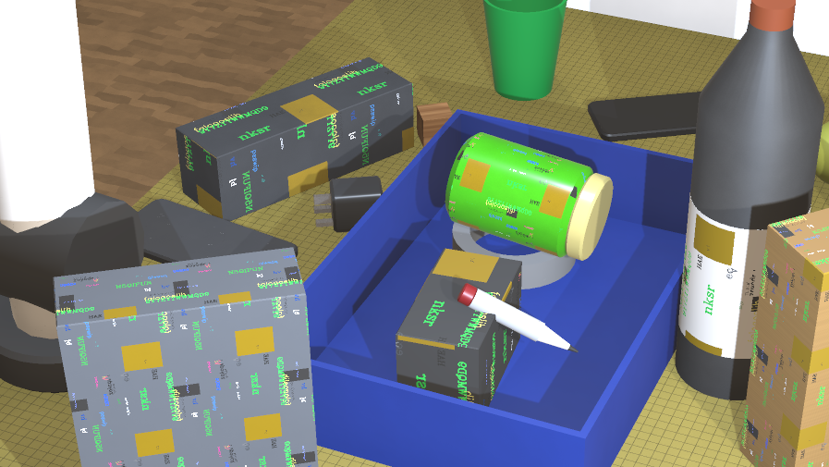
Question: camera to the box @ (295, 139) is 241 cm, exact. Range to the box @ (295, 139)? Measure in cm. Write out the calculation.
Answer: Distance from the camera = 241.0 cm (your figure)
No estimate is needed, so the answer is 241.0 cm.
